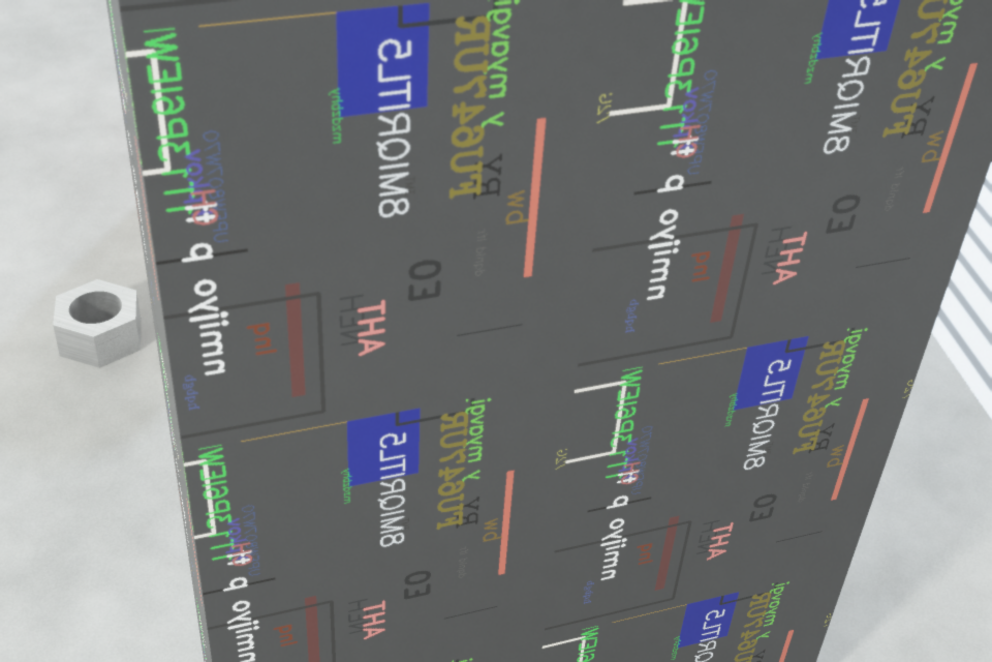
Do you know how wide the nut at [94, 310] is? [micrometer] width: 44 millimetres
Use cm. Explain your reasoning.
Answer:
Physical span = 4.4 cm (from the question)
No estimate is needed, so the answer is 4.4 cm.
